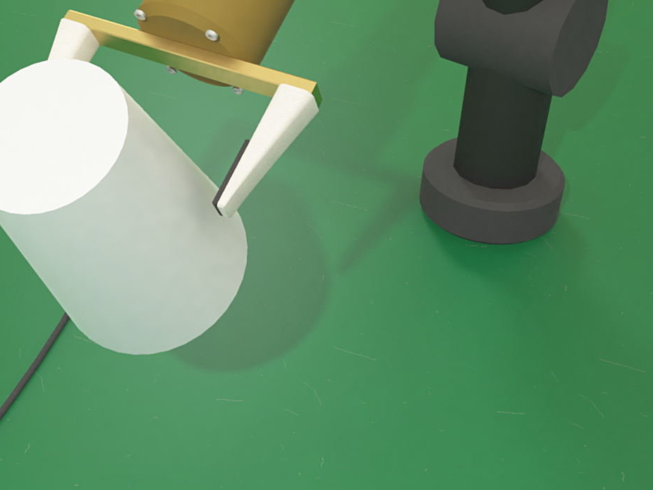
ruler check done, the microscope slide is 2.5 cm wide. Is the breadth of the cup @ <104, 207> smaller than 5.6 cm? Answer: nope
